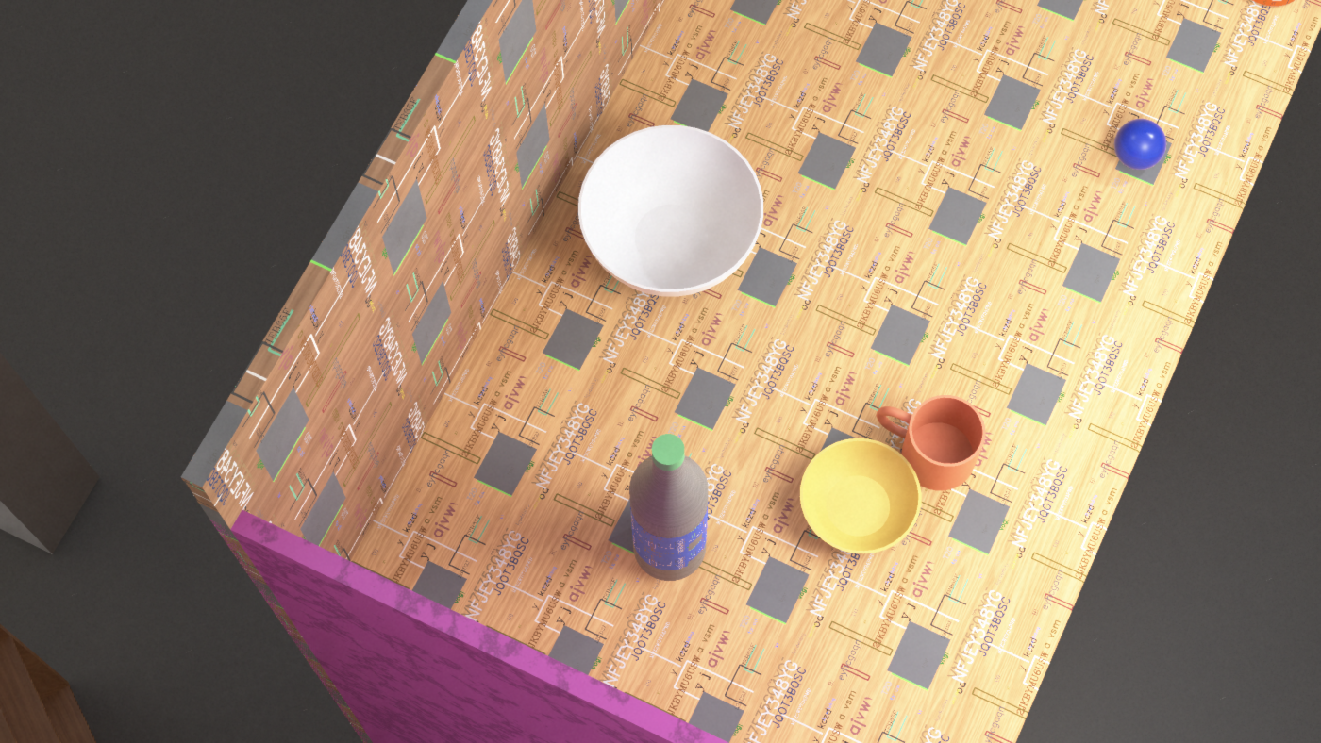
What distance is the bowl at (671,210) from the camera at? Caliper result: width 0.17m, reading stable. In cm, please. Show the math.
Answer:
True size = 17.0 cm (given)
Edges: (608, 147), (734, 272)
Apparent size = √((734 − 608)² + (272 − 147)²) = 177 px
Focal length ≈ 2090 px
Distance = focal length × true size / apparent size = 2090 × 17.0 / 177 = 200.7 cm
